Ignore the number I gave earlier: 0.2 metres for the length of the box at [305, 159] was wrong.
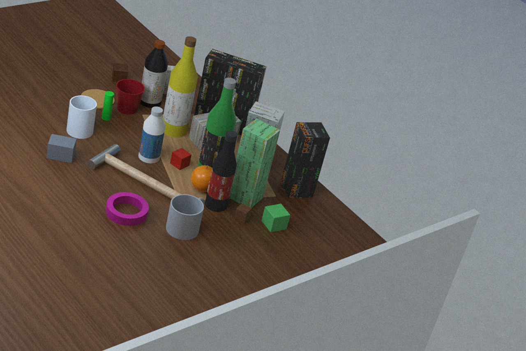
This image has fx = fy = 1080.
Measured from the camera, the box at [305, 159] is 2.88 metres away.
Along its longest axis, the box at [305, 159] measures 0.22 metres.
